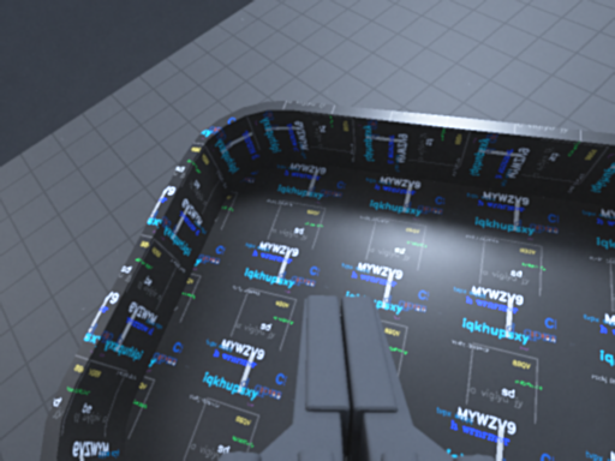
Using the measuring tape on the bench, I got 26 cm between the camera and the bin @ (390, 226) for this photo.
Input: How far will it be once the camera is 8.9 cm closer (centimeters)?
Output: 17.1 cm
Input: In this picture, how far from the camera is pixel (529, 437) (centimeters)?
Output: Around 19.3 cm
